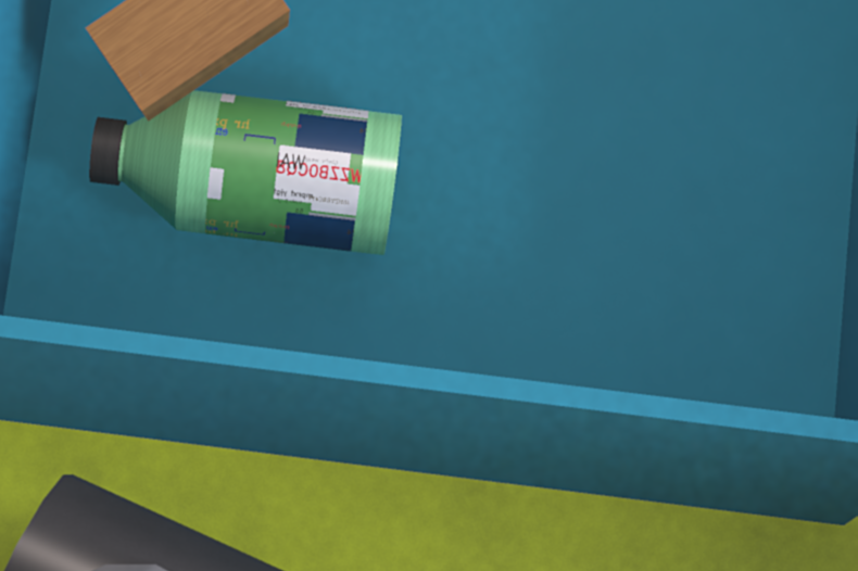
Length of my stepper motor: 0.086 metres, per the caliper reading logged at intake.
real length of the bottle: 0.137 metres
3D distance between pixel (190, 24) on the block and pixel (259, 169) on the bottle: 0.078 metres
